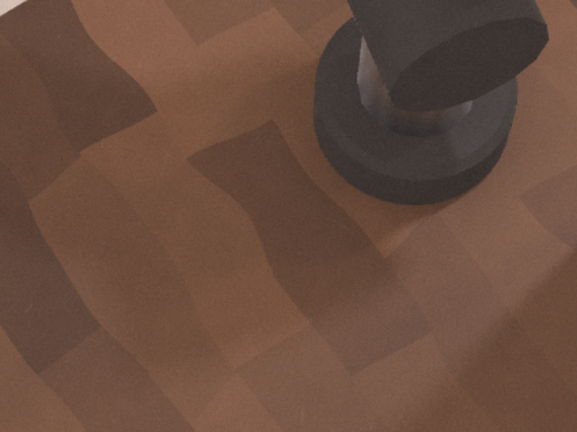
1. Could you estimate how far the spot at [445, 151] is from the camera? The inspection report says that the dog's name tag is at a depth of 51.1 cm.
~87 cm
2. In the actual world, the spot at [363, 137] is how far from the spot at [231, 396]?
~12.3 cm
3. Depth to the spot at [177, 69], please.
~92.2 cm
